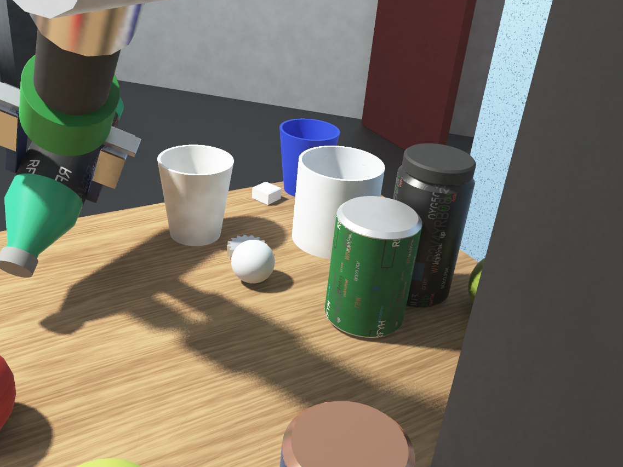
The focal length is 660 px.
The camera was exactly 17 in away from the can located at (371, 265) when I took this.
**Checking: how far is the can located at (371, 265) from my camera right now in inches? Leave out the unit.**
17

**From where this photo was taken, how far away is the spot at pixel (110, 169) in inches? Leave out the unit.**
16.4

